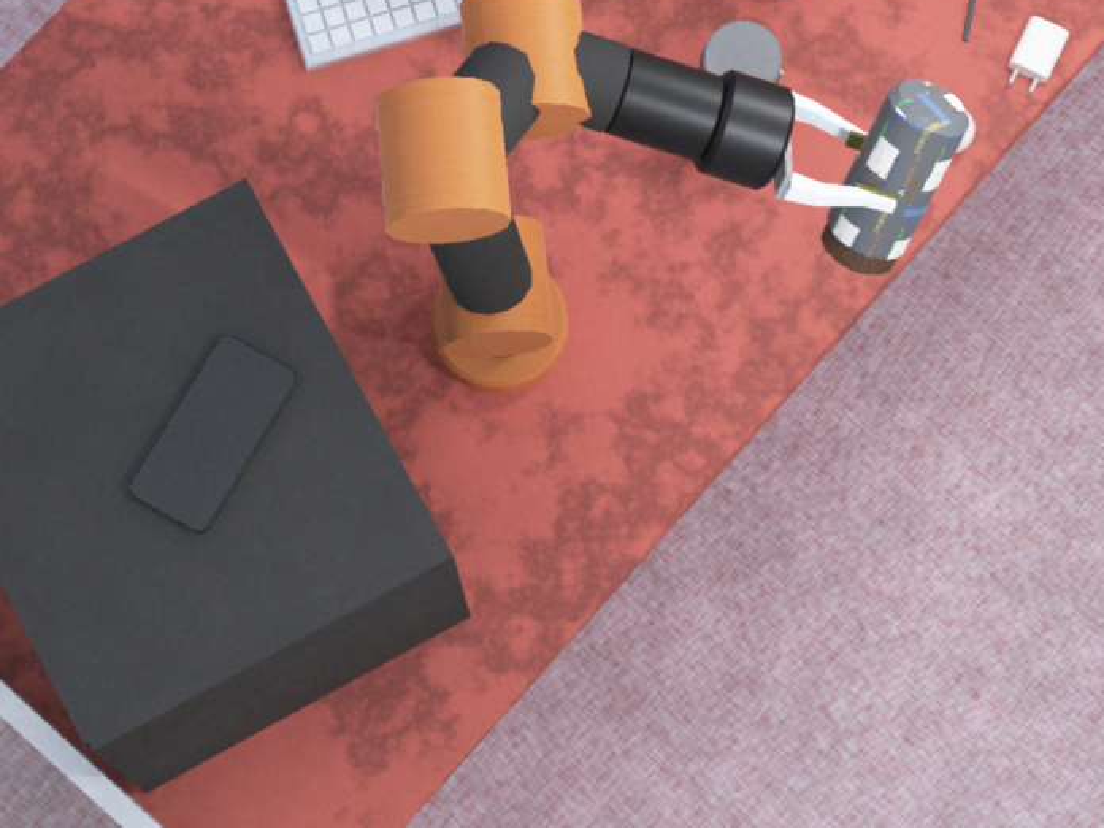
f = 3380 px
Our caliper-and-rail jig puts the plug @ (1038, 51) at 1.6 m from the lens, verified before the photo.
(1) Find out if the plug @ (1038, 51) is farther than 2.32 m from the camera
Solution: No.
